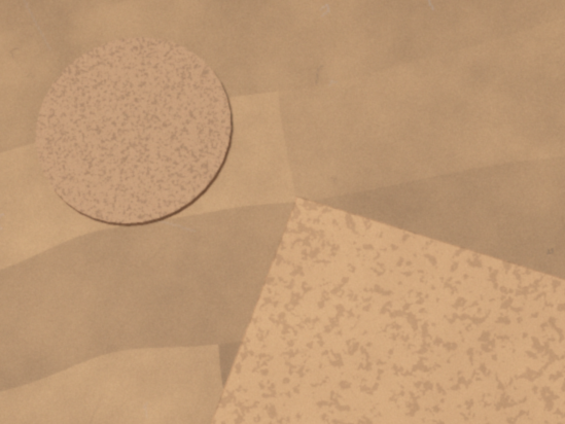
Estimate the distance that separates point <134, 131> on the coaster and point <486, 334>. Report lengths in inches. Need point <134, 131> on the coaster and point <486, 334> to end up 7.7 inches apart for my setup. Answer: 7.2 inches
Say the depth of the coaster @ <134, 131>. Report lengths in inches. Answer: 36.5 inches
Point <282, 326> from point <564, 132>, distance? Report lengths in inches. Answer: 5.8 inches
